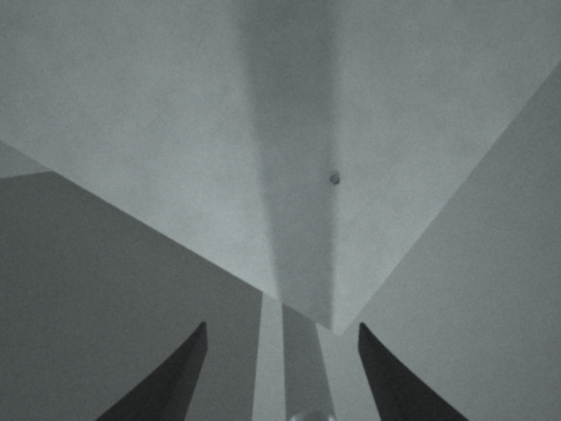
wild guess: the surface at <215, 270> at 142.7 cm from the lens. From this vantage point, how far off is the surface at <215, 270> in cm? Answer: 106.3
